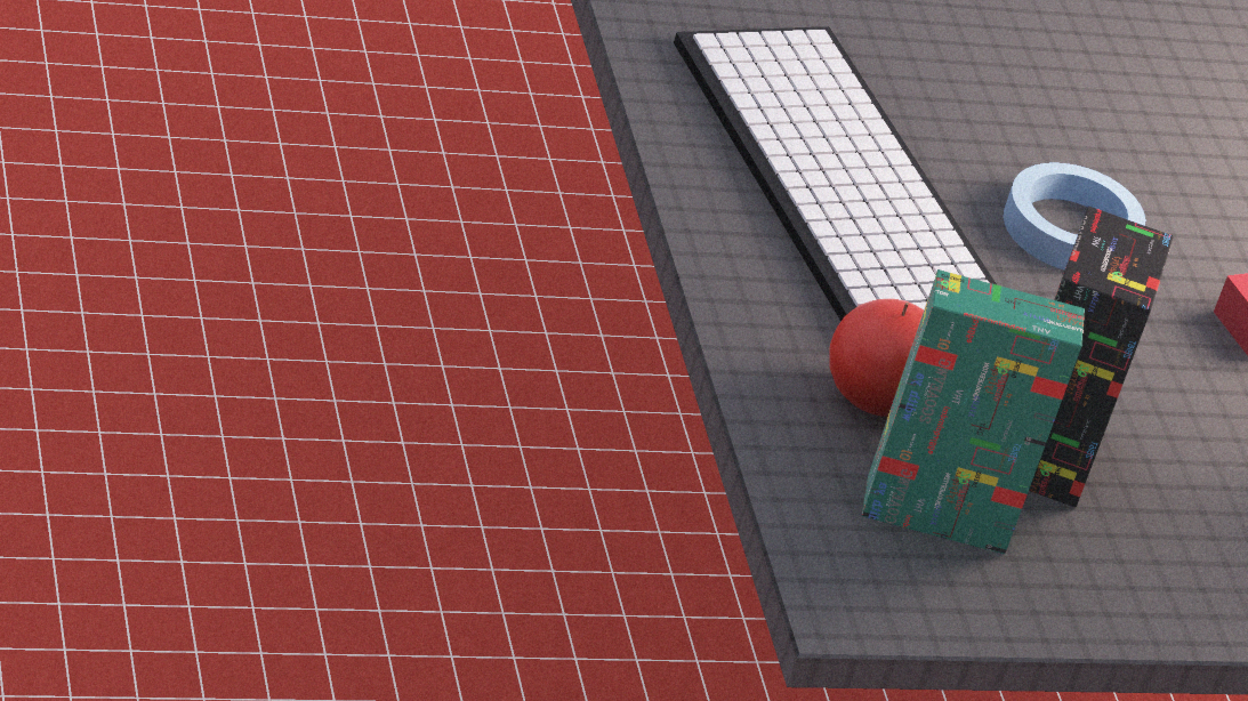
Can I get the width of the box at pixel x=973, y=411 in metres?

0.1

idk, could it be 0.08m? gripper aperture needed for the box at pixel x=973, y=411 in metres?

0.1

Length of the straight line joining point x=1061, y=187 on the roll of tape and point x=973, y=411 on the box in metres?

0.44

